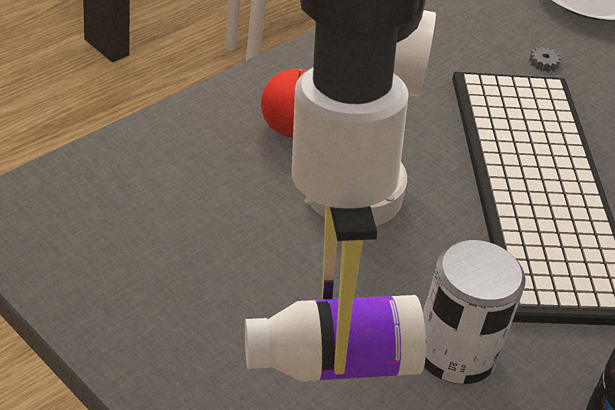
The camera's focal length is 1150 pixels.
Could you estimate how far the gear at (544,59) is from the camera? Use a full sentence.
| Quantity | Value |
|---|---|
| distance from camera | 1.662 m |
In camera coordinates, the gear at (544,59) has a depth of 1.662 m.
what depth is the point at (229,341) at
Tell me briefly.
The point at (229,341) is at a depth of 1.239 m.
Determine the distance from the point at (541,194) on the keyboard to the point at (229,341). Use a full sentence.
Going straight from the point at (541,194) on the keyboard to the point at (229,341) covers 0.455 m.
